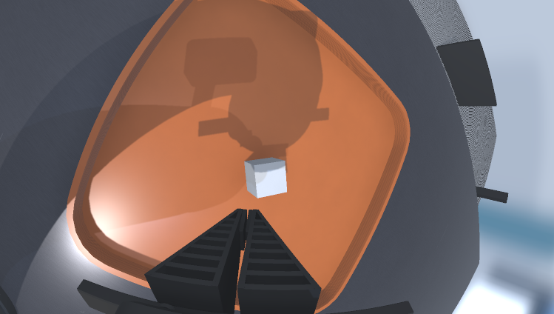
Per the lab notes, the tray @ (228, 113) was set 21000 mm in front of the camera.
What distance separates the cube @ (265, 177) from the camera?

188 mm

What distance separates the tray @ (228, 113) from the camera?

Roughly 197 mm. The 21000 mm figure must have the wrong number or unit.

